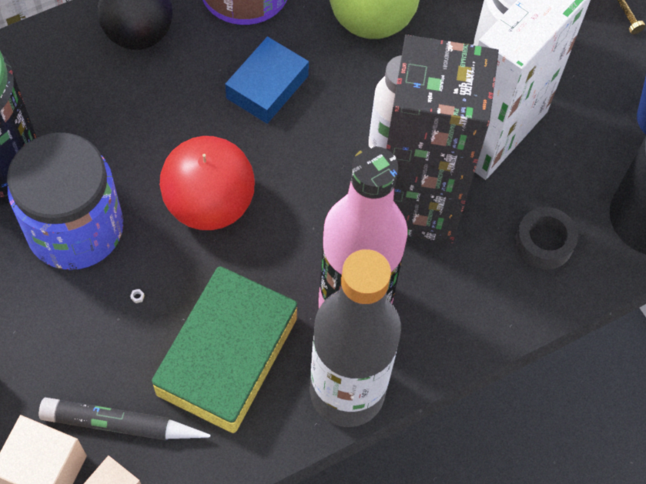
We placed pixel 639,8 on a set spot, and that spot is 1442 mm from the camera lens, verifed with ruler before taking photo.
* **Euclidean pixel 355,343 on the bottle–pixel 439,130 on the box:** 222 mm.
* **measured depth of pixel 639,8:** 1442 mm.
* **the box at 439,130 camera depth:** 1092 mm.
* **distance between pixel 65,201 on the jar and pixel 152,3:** 293 mm.
